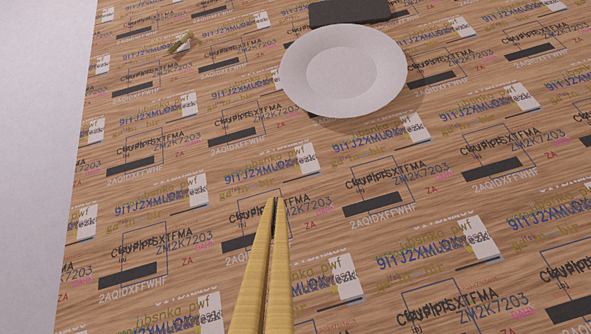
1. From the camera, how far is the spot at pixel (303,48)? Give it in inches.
17.3 inches
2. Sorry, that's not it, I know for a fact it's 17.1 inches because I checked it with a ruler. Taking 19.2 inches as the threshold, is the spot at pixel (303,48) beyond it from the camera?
No
